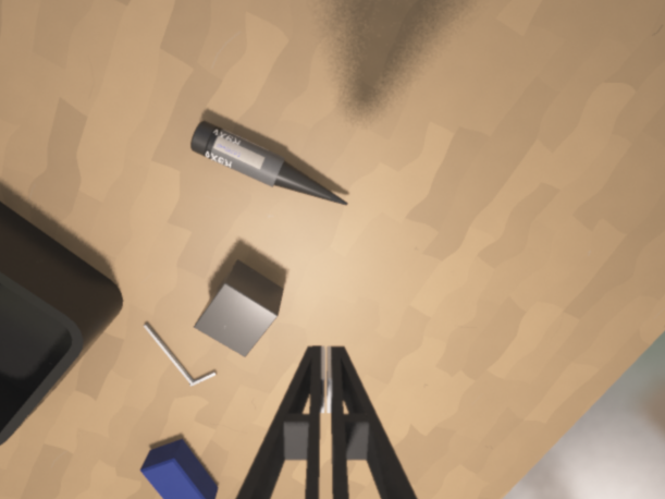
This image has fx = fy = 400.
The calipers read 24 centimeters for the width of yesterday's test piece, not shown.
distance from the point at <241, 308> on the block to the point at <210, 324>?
About 2.1 centimeters.

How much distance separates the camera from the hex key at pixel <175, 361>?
It's 27.8 centimeters away.

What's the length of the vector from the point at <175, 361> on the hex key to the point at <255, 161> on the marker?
Approximately 15.6 centimeters.

